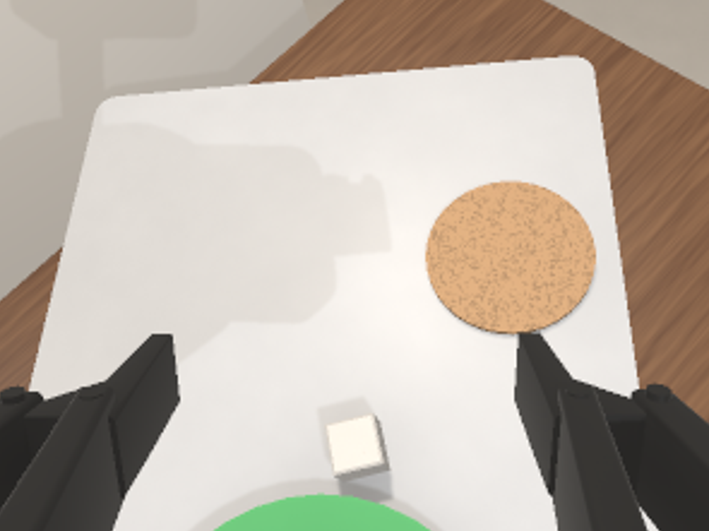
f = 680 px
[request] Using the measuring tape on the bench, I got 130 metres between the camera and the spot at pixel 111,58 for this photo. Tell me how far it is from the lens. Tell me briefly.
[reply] Roughly 0.727 metres. The 130 metres figure must have the wrong number or unit.
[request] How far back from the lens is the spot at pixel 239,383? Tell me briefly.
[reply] Its depth is about 0.424 metres.
